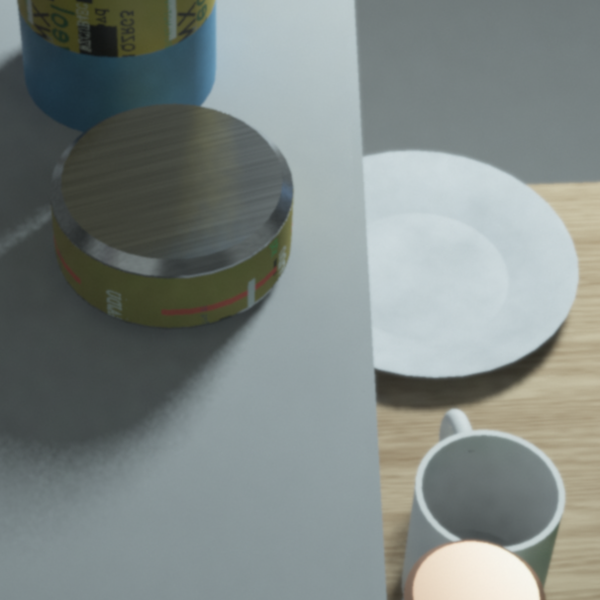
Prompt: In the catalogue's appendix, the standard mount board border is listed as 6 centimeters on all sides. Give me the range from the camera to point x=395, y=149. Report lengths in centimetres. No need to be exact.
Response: About 212 centimeters.

